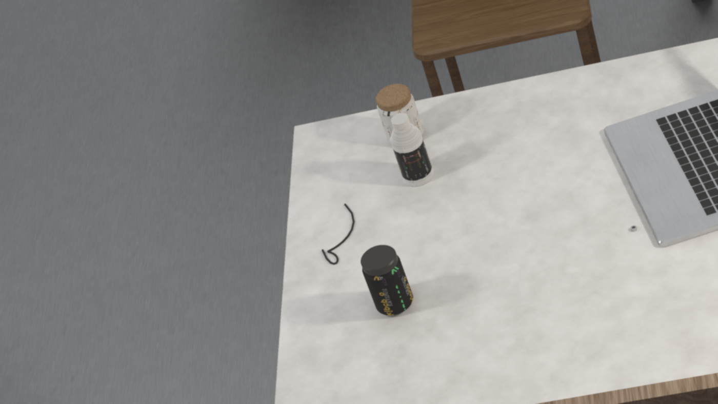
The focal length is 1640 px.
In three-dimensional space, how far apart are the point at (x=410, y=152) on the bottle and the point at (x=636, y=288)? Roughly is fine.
Measured point to point, the point at (x=410, y=152) on the bottle and the point at (x=636, y=288) are 49 cm apart.

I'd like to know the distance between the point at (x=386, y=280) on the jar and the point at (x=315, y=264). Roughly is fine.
The segment joining the point at (x=386, y=280) on the jar and the point at (x=315, y=264) has a length of 23 cm.

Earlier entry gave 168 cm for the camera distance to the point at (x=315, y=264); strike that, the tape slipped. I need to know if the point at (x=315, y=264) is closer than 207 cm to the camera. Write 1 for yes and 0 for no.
0

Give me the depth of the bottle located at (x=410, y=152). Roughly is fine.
The camera is separated from the bottle located at (x=410, y=152) by 280 cm.

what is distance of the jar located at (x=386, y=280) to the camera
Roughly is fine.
The camera sees the jar located at (x=386, y=280) at a depth of 258 cm.

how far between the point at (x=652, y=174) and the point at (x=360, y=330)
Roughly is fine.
The distance from the point at (x=652, y=174) to the point at (x=360, y=330) is 55 cm.

